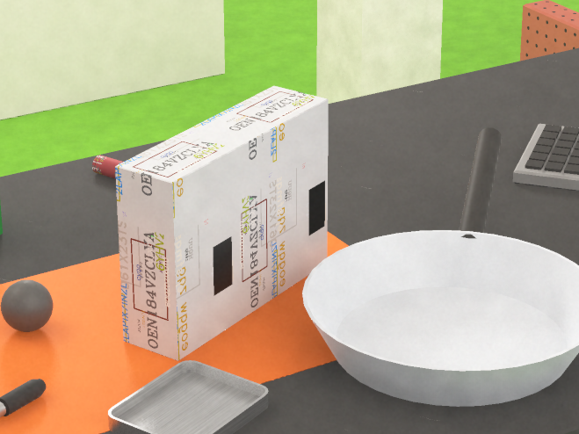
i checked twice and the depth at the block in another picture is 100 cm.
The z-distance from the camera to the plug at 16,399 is 132 cm.
